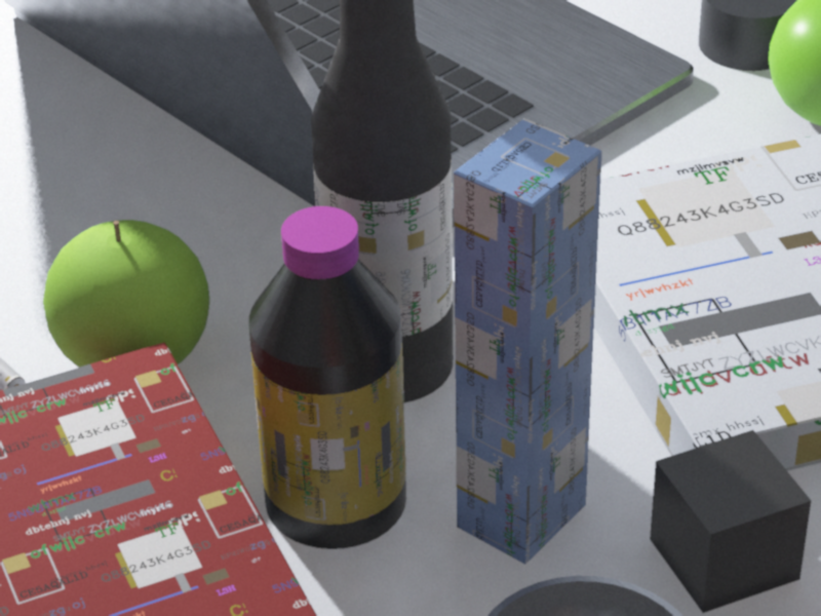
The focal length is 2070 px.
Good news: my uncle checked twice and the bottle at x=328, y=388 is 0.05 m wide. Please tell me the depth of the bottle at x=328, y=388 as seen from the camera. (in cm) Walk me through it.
True size ≈ 5.0 cm (as stated)
Opposite edges: (254, 380), (402, 374)
Size in pixels = √((402 - 254)² + (380 - 374)²) = 148 px
Distance = focal length · true size / size in pixels = 2070 · 5.0 / 148 = 69.9 cm
